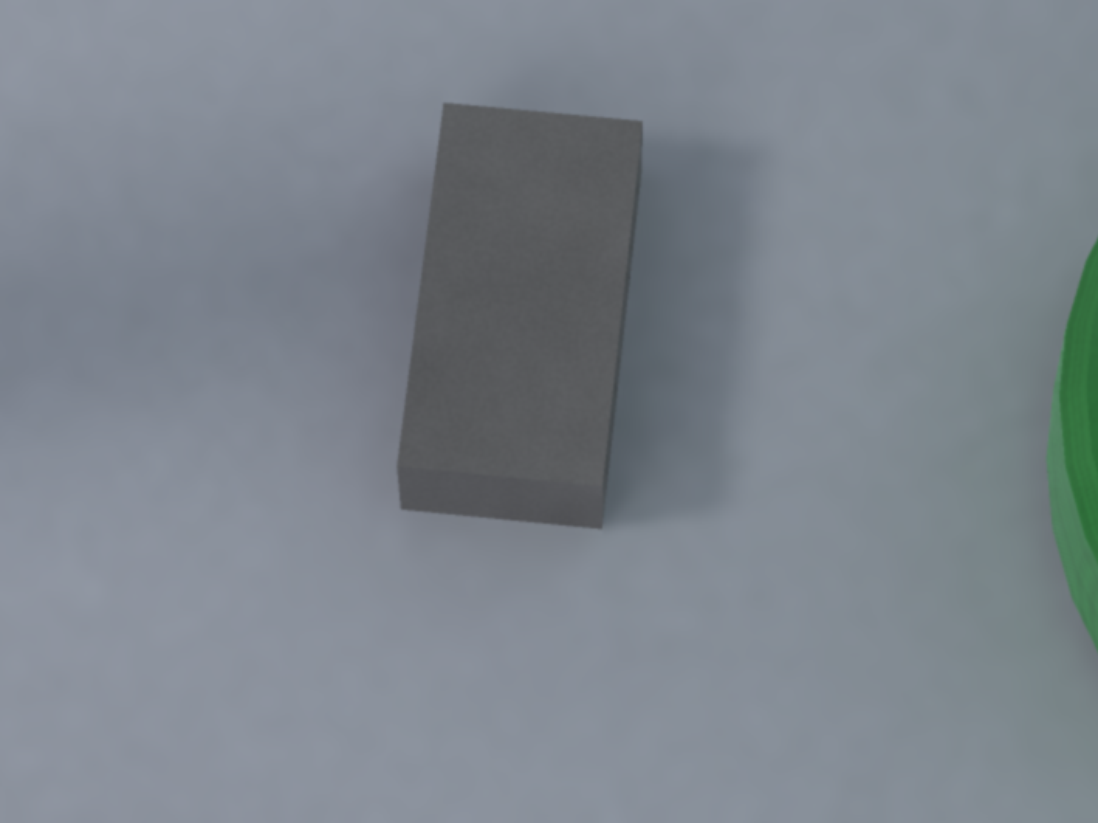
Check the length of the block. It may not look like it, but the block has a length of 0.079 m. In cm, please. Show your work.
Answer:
True size = 7.9 cm (from the question)
There's nothing to calculate: the length is 7.9 cm.
